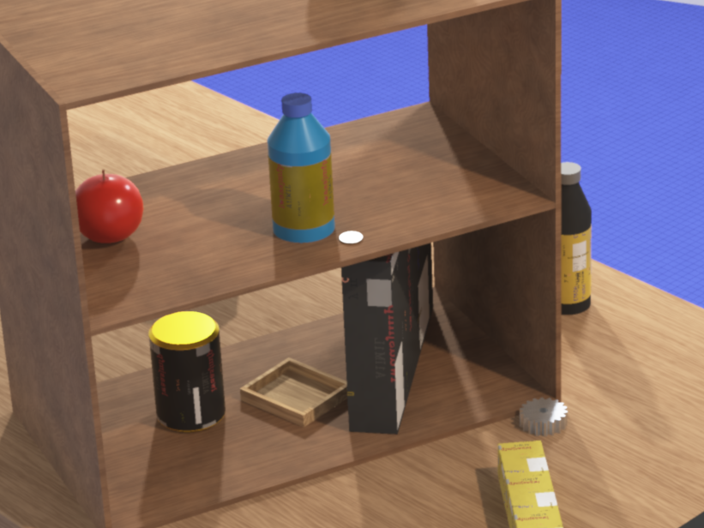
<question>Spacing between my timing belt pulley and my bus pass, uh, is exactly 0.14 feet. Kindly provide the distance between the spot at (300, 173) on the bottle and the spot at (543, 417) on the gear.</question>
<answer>About 1.3 feet</answer>
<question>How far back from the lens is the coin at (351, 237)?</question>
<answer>About 8.3 feet</answer>
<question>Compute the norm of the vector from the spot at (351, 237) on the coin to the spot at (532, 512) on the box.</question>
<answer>About 1.1 feet</answer>
